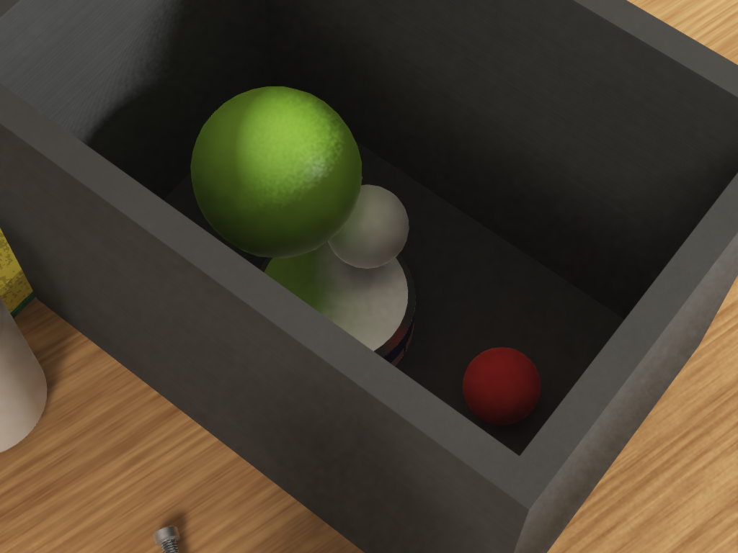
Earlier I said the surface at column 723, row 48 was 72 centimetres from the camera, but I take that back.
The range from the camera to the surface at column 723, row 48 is 79.4 centimetres.
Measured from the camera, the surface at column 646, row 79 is 54.2 centimetres away.
